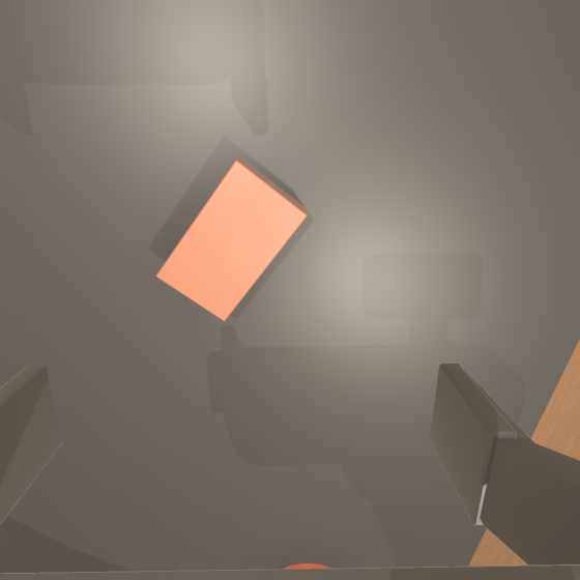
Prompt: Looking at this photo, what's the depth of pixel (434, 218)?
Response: Approx. 27 cm.

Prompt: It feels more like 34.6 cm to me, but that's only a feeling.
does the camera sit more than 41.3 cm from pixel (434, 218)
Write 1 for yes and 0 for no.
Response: 0

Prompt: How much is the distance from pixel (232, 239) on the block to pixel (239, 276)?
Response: Approx. 2.3 cm.

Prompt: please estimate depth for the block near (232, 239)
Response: Approx. 24.3 cm.

